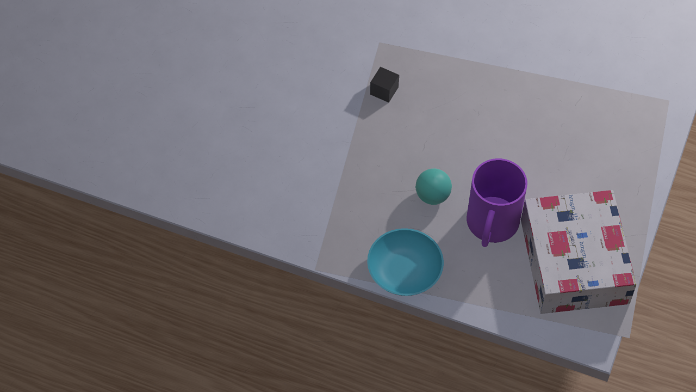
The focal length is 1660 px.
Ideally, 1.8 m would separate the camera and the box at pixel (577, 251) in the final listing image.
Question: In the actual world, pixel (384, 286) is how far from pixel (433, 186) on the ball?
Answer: 0.18 m

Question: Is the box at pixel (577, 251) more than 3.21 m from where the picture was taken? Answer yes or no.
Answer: No

